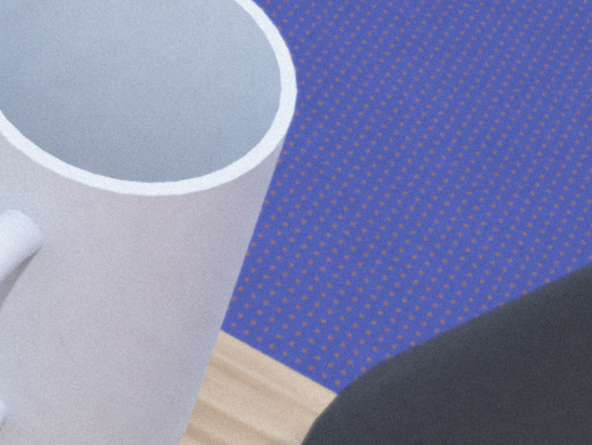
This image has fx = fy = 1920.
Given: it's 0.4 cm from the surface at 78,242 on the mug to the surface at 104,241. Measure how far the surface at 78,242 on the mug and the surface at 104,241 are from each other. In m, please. 0.004
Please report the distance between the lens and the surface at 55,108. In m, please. 0.328
